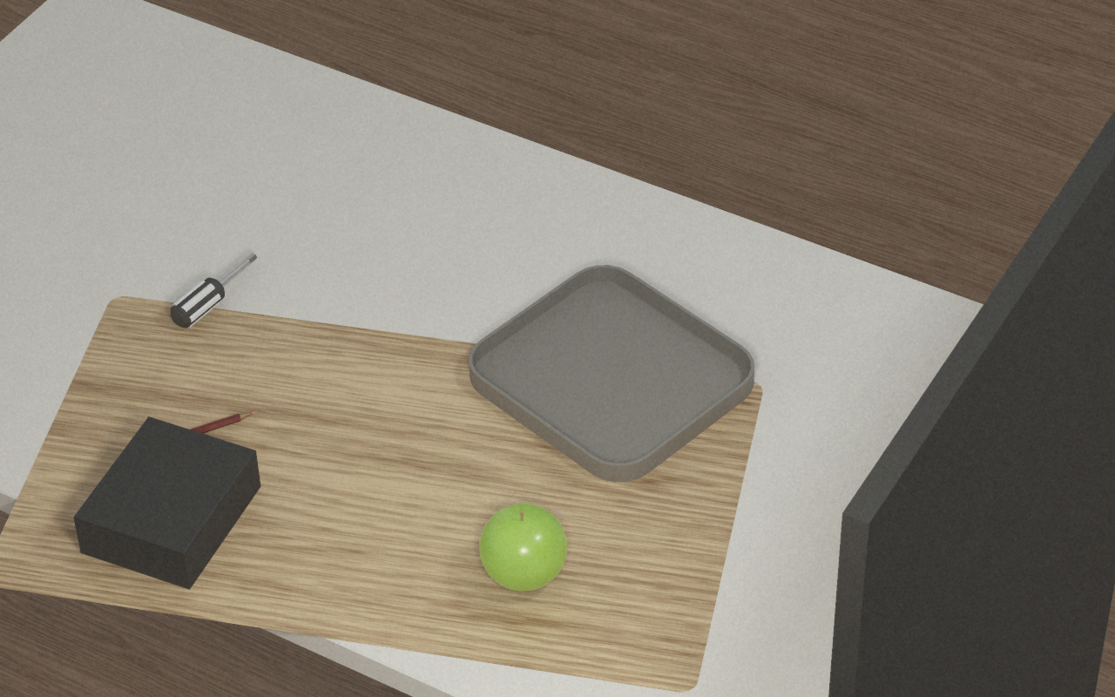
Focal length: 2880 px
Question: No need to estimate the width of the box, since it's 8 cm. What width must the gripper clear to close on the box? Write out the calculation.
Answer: True size: about 8.0 cm (from the question)
There's nothing to calculate: the width is 8.0 cm.
